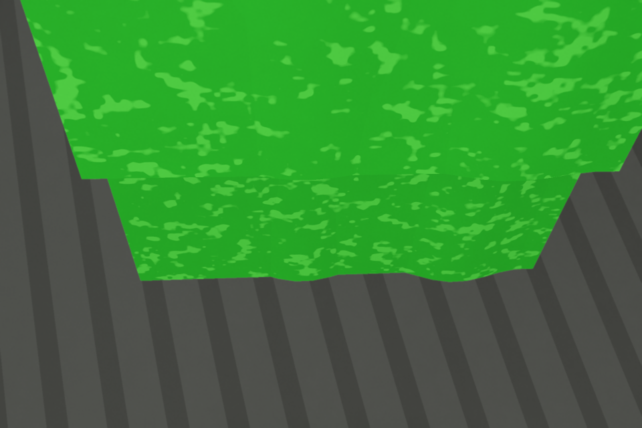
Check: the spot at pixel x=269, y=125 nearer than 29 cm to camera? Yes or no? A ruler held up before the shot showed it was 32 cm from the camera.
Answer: no
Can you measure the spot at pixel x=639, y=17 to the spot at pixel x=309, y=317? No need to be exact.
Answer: about 42 cm
